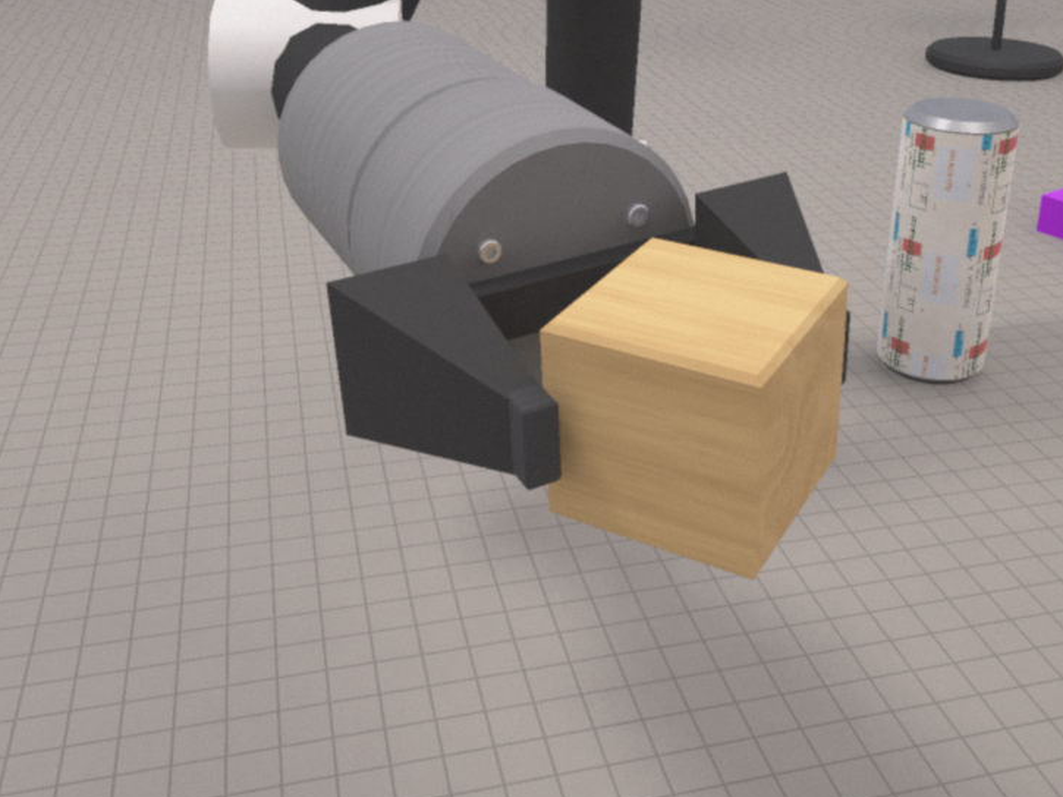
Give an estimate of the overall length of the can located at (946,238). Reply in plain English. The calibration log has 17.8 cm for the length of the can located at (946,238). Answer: 17.8 cm.
